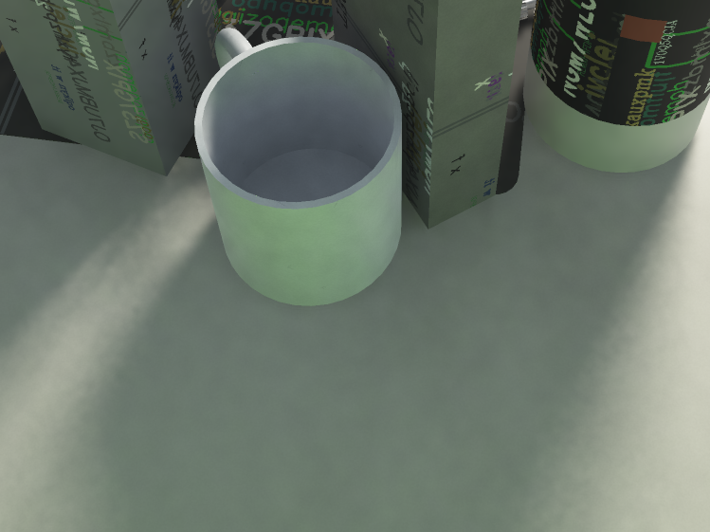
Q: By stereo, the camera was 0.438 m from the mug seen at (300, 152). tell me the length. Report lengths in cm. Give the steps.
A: Depth ≈ 43.8 cm (as stated)
Opposite edges: (298, 37), (298, 304)
Span in pixels = 304 − 37 = 267 px
Focal length ≈ 1130 px
Physical span = depth × span in pixels ÷ focal length = 43.8 × 267 ÷ 1130 = 10.3 cm
